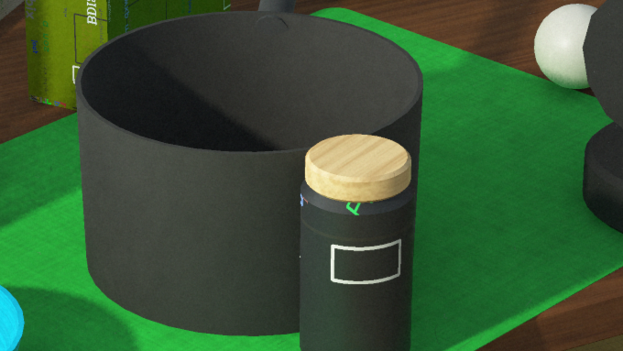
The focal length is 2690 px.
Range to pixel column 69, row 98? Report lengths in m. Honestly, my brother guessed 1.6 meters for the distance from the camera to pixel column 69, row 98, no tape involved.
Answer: 1.77
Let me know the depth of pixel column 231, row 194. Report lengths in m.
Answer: 1.47
